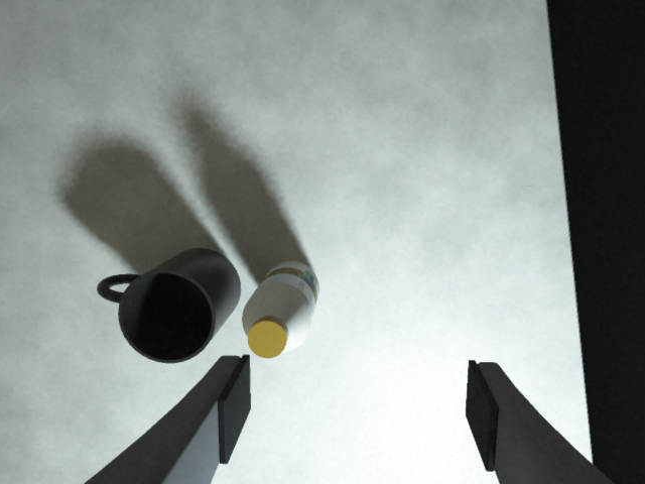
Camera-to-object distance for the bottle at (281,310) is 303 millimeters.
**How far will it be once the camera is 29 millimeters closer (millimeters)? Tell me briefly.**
That comes to 274 millimeters.

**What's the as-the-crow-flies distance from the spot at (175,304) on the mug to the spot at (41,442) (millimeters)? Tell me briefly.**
Straight line: 162 millimeters.

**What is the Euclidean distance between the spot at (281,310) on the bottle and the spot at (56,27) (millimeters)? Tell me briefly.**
It comes to 256 millimeters.

